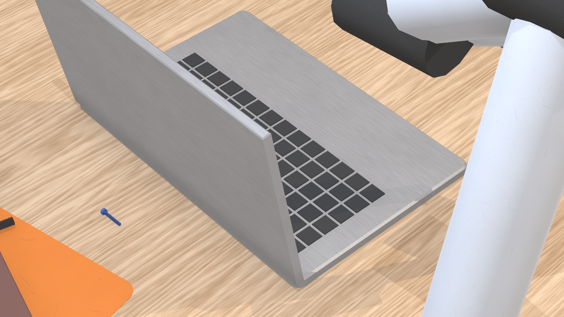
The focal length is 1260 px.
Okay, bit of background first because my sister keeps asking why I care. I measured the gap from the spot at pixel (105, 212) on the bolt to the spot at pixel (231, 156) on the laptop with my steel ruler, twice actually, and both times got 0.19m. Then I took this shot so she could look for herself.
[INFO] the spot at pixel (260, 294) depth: 1.047m
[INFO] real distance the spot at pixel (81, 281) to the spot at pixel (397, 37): 0.411m
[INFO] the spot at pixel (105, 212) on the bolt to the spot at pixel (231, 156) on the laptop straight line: 0.19m
